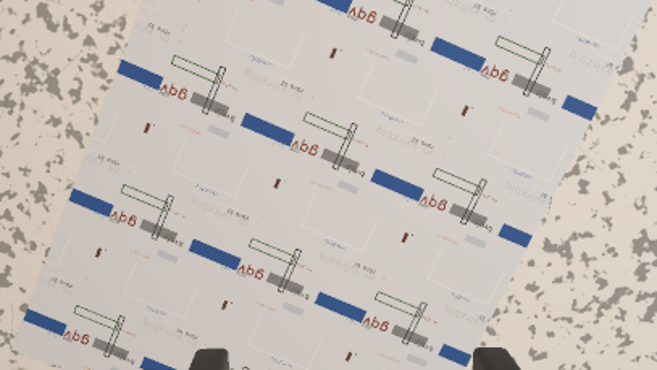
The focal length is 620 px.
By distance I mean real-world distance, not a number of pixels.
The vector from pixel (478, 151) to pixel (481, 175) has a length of 1.2cm.
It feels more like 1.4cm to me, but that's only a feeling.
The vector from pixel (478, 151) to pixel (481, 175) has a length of 1.2cm.
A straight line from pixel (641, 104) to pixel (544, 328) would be 11.6cm long.
